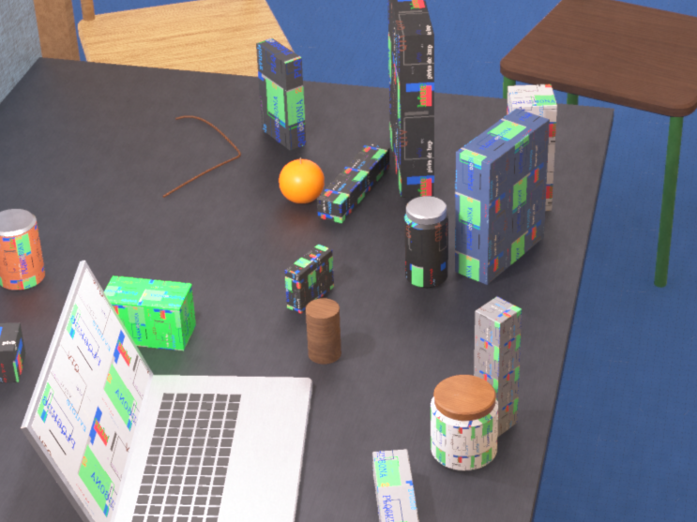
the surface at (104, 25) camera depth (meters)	3.64
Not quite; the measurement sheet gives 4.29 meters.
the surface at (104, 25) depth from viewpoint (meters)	4.29
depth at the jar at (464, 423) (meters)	2.45
